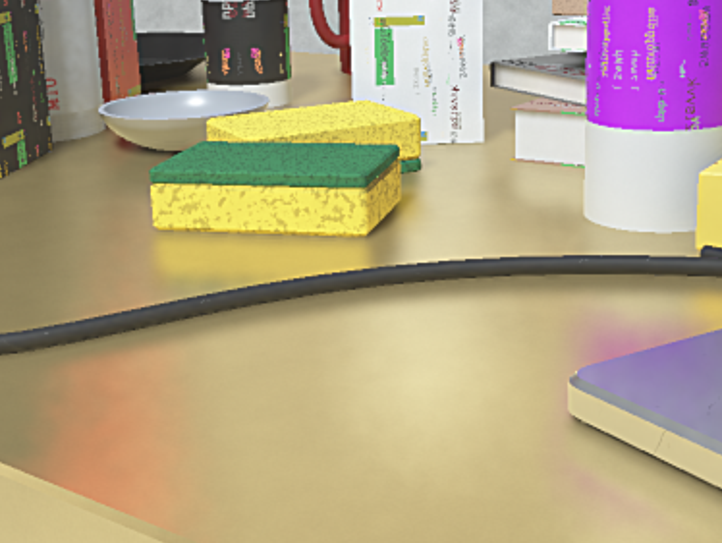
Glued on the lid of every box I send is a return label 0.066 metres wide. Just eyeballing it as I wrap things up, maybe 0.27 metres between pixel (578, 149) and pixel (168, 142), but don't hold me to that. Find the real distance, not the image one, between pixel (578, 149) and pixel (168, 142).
Approx. 0.213 metres
